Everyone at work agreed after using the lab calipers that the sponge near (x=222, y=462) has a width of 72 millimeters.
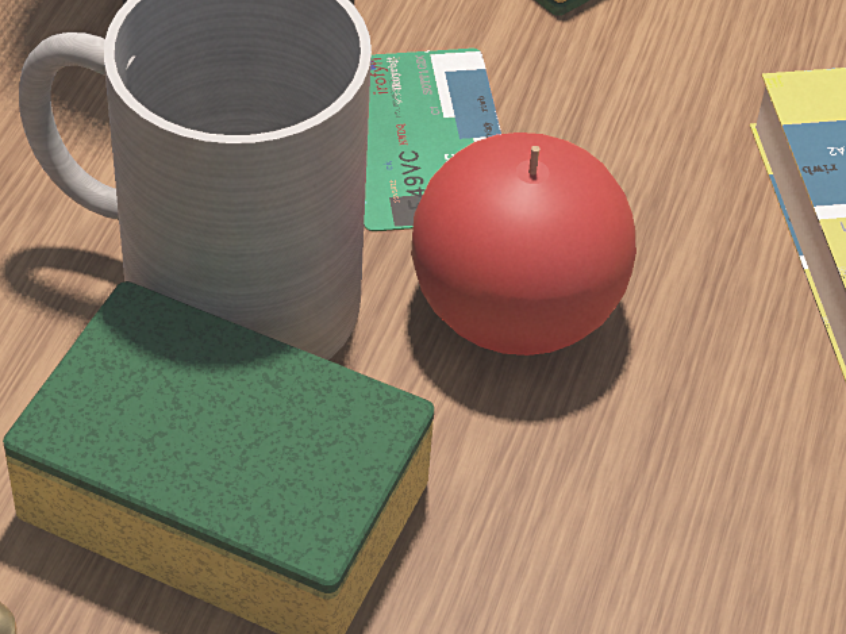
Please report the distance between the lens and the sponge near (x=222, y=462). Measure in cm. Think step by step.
True size ≈ 7.2 cm (from the question)
Opposite edges: (161, 582), (270, 337)
Apparent size = √((270 − 161)² + (582 − 337)²) = 268 px
Focal length ≈ 1960 px
Depth = focal length × true size ÷ apparent size = 1960 × 7.2 ÷ 268 = 52.7 cm
